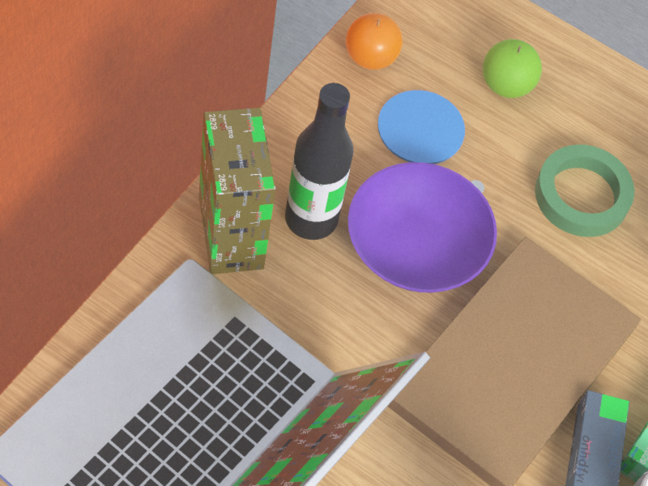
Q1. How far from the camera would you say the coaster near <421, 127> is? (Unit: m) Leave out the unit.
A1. 1.68

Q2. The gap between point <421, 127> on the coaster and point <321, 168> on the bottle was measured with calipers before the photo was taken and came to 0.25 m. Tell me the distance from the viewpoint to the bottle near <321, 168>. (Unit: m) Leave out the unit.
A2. 1.5

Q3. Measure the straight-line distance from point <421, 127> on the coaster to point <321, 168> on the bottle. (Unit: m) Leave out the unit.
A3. 0.25

